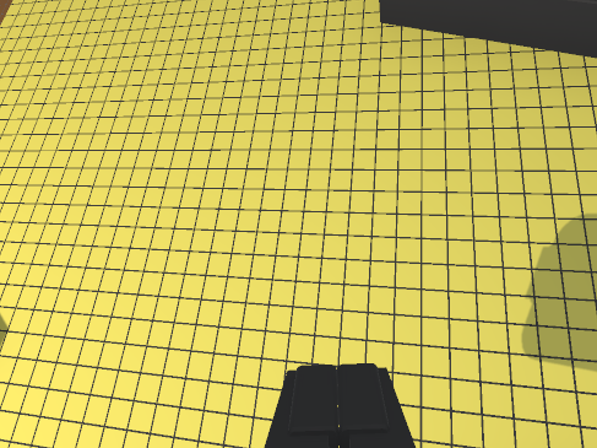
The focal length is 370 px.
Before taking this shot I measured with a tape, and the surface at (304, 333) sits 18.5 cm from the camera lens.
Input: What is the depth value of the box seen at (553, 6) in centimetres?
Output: 16.7
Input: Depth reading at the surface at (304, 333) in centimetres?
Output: 18.5
